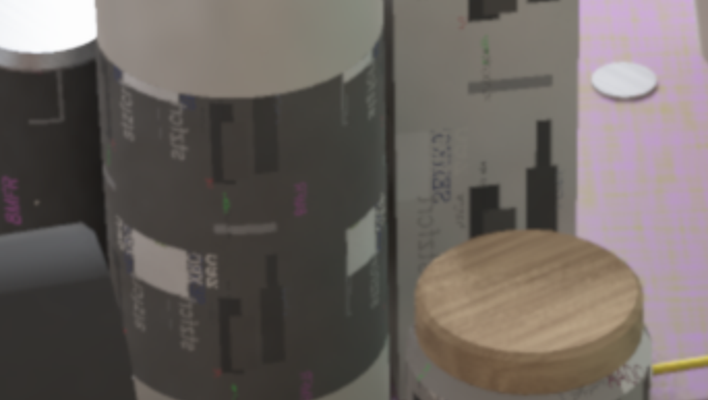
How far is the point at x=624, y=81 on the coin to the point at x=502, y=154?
219mm
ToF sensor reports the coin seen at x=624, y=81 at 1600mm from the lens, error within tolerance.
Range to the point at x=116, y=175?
1323mm
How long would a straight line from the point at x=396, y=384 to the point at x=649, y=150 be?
189mm
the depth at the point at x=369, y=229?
1336mm
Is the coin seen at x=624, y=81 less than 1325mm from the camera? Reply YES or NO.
NO
